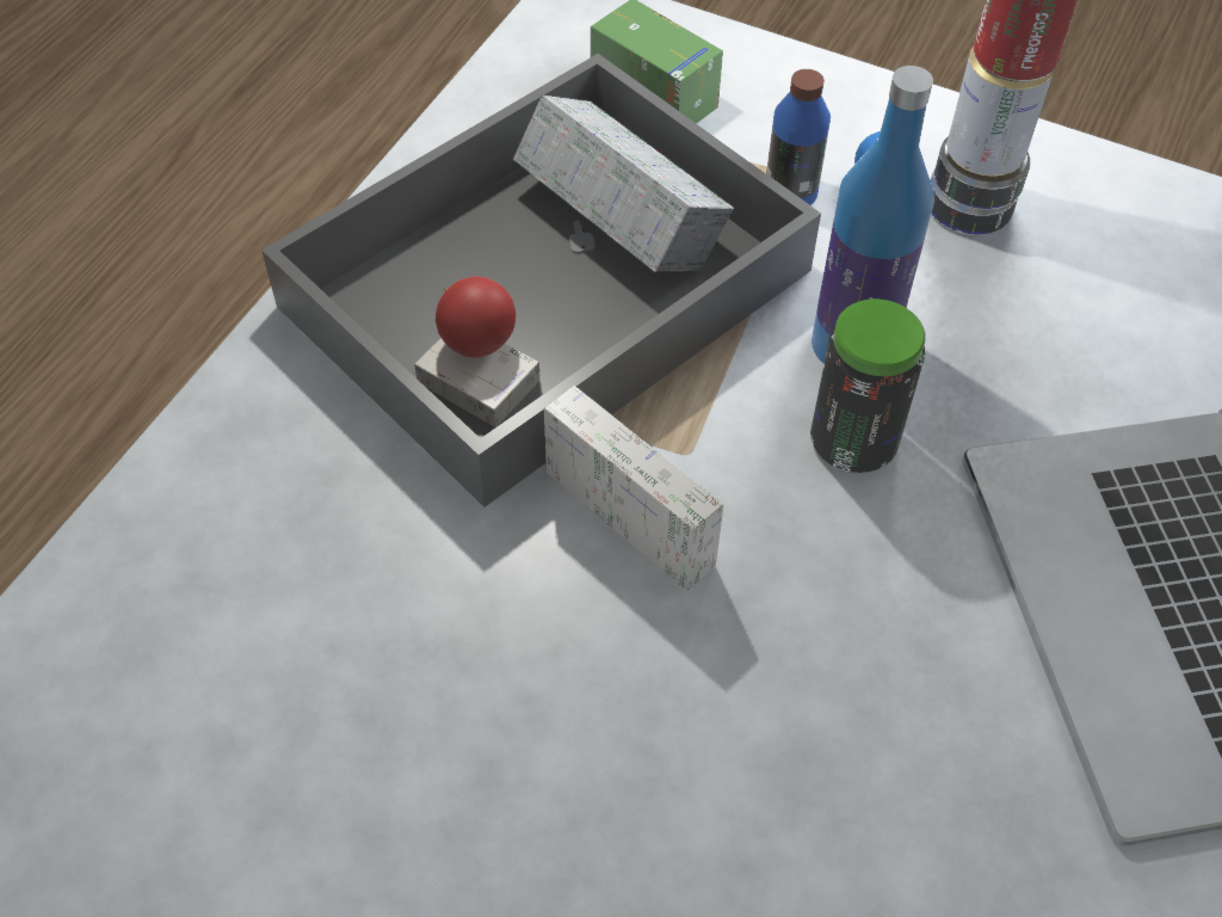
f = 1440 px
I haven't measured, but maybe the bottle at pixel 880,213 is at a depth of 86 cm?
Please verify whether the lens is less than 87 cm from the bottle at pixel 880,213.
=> no
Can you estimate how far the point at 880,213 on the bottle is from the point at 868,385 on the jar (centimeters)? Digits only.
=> 13.6
